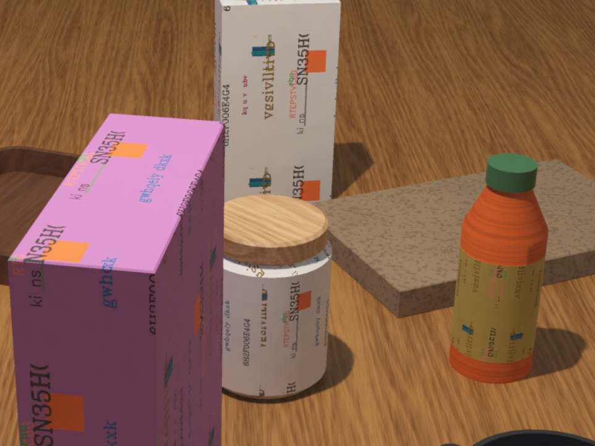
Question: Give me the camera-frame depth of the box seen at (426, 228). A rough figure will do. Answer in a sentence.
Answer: I'd estimate 99 cm.

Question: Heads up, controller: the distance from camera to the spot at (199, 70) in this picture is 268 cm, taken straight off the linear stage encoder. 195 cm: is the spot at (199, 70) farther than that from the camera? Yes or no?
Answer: yes

